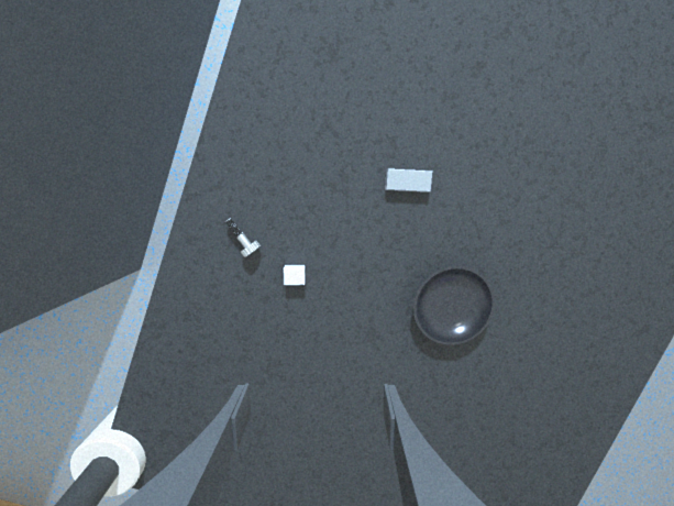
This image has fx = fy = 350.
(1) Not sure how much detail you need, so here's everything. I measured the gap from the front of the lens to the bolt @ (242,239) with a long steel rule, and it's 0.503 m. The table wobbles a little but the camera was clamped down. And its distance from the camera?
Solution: 0.503 m
